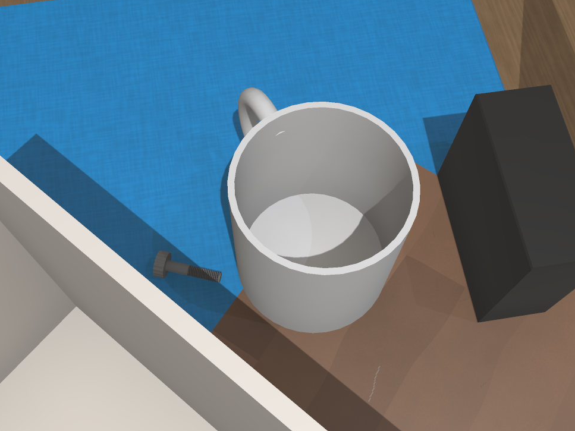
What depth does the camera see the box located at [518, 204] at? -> Approximately 310 millimeters.
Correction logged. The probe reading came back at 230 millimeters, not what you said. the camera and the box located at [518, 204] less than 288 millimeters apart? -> yes
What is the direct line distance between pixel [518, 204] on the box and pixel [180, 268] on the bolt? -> I get 130 millimeters.
